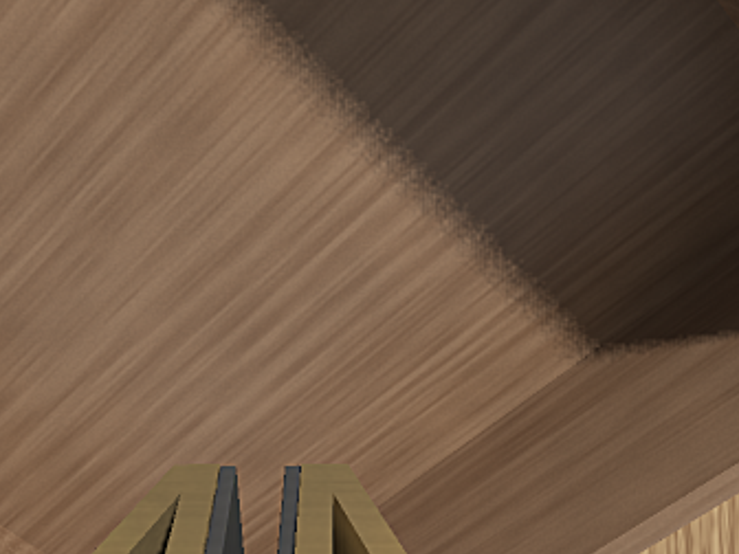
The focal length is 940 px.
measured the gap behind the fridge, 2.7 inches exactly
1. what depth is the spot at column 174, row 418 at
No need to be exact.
It's 10 inches away.
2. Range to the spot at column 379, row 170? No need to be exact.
Around 9 inches.
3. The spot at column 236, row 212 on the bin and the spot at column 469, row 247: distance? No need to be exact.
Roughly 2 inches.
